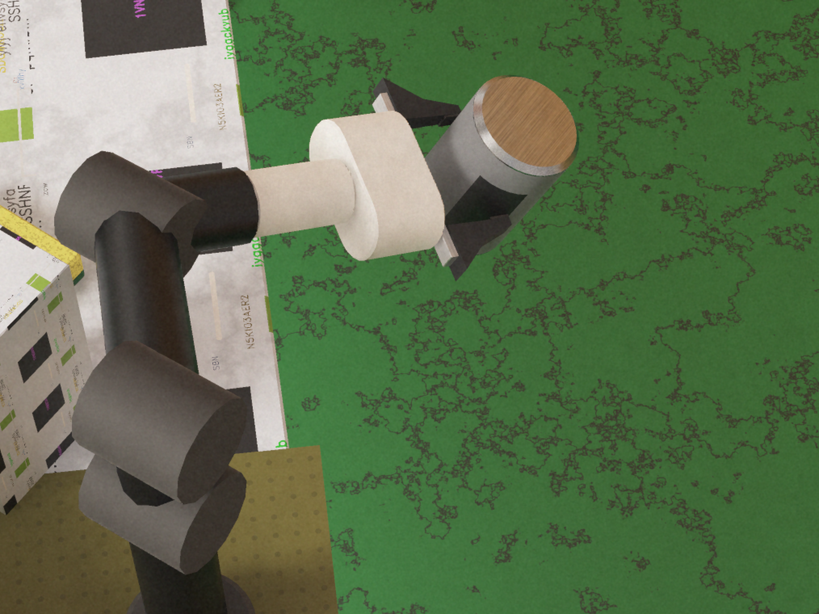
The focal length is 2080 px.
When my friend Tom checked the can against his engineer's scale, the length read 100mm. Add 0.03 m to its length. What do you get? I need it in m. 0.13 m
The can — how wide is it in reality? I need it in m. 0.07 m
